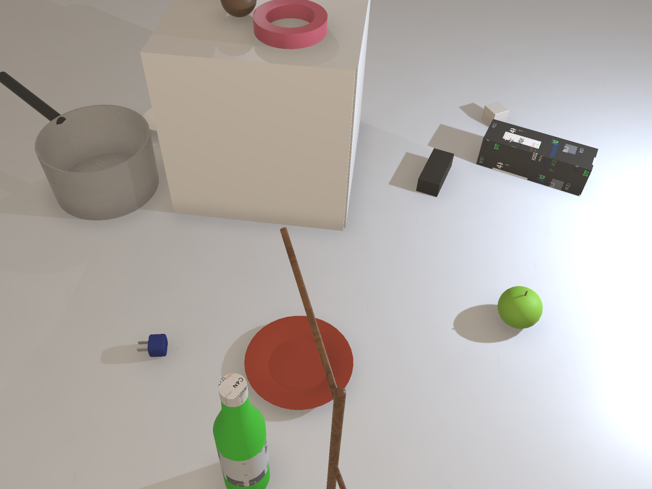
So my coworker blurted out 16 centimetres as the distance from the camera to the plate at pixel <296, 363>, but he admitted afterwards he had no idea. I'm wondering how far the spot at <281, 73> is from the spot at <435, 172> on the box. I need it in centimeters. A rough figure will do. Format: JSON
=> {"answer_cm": 41}
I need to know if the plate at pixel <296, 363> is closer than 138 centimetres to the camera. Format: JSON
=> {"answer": true}
